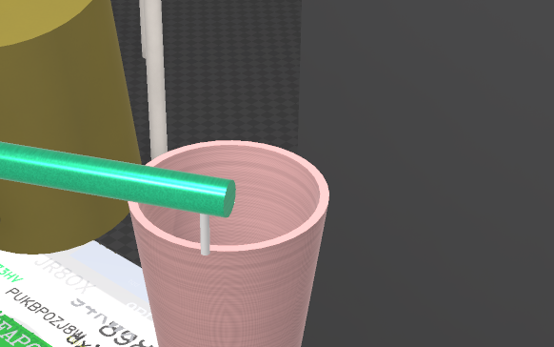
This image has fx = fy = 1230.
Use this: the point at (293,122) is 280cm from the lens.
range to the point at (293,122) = 280cm
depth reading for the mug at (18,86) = 60.1cm
